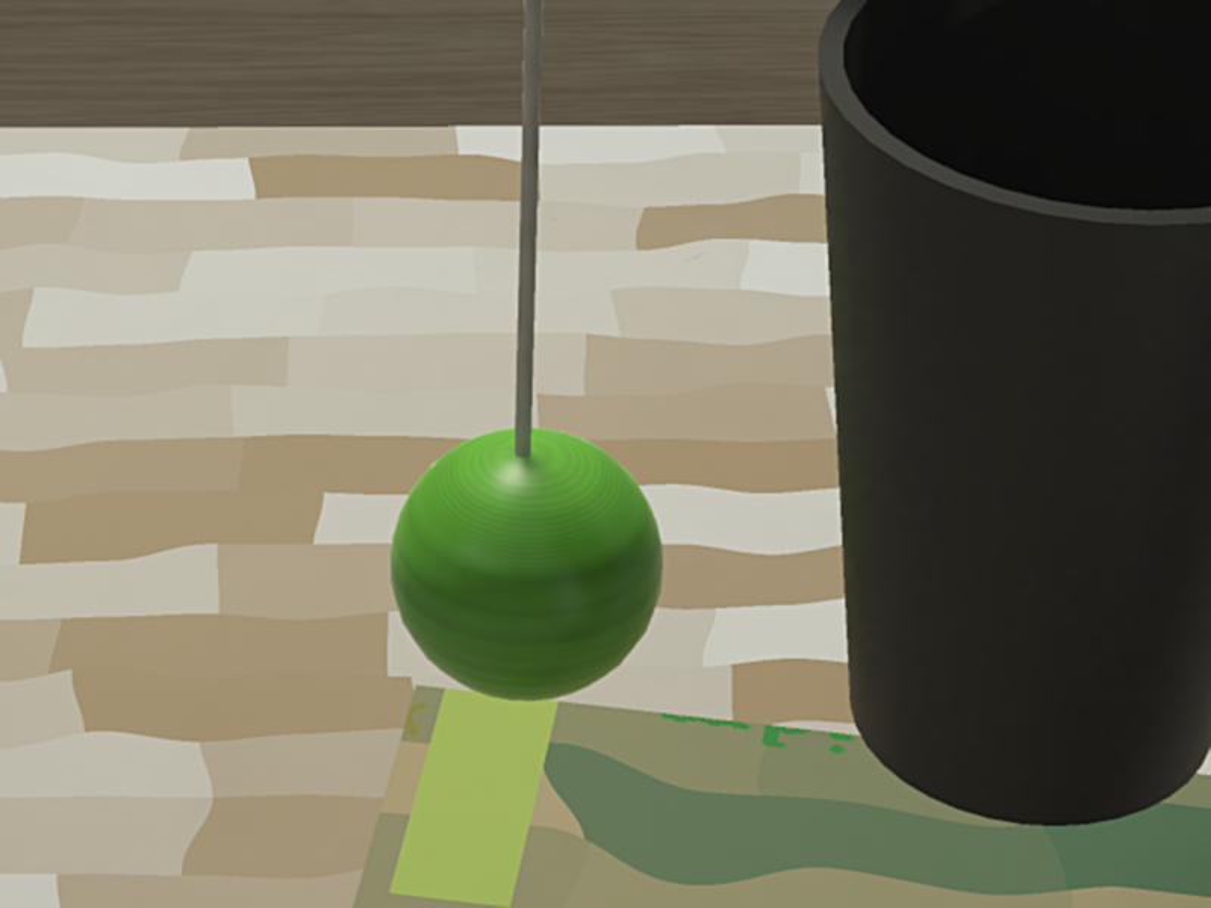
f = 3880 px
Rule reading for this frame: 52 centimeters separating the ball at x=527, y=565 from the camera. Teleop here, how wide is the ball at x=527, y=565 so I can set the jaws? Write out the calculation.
Distance from the camera ≈ 52.0 cm (as stated)
Edges: (391, 564), (662, 564)
Span in pixels = 662 - 391 = 271 px
Physical span = distance from the camera * span in pixels / focal length = 52.0 * 271 / 3880 = 3.6 cm
